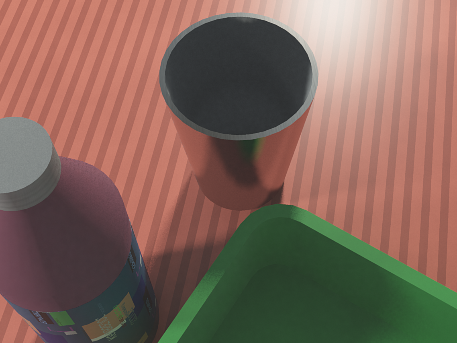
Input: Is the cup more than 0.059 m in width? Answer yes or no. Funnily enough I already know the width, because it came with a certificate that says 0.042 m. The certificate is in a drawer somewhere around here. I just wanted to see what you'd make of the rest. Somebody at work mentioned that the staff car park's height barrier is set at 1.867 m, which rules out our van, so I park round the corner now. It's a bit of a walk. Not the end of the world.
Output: no
